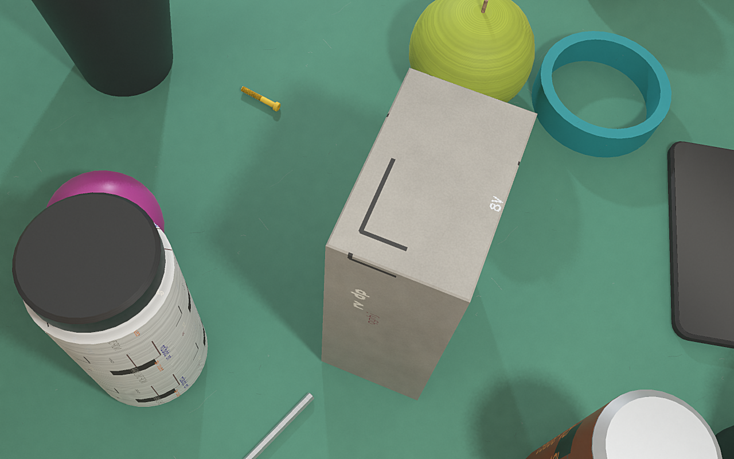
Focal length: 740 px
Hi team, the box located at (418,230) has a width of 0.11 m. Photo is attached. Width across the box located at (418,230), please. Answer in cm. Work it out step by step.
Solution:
Actual span ~ 11.0 cm (given)
So the width is 11.0 cm.
